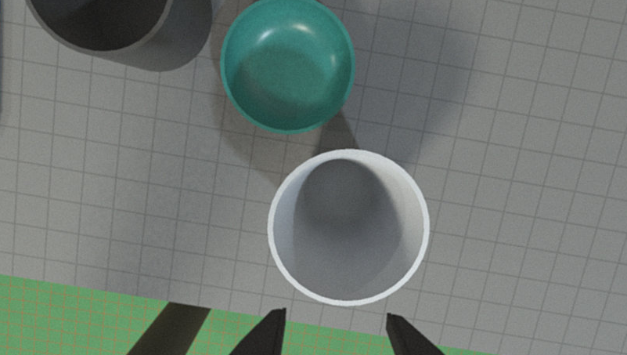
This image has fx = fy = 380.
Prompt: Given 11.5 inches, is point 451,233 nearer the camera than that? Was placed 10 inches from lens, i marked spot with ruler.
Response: Yes.

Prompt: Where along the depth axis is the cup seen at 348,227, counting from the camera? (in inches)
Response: 9.7

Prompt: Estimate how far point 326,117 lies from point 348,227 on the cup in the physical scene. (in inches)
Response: 2.9

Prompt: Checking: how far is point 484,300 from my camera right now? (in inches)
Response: 10.3

